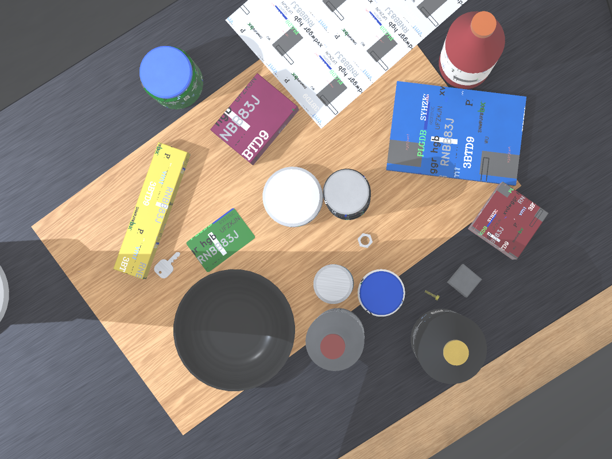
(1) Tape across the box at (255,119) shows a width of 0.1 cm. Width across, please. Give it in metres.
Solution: I think there's been a mix-up: it looks like 0.1 meters, not 0.1 cm.
